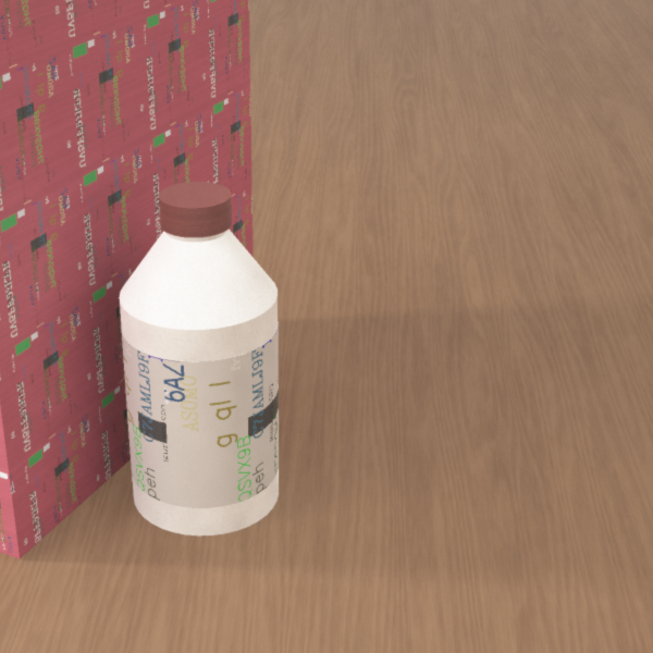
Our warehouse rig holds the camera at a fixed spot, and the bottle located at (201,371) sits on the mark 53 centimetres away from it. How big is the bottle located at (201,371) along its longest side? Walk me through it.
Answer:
Depth = 53.0 cm (given)
Endpoints: (195, 182), (204, 534)
Span in the image = √((204 − 195)² + (534 − 182)²) = 352 px
Focal length ≈ 1240 px
True span = depth × span in the image ÷ focal length = 53.0 × 352 ÷ 1240 = 15.0 cm
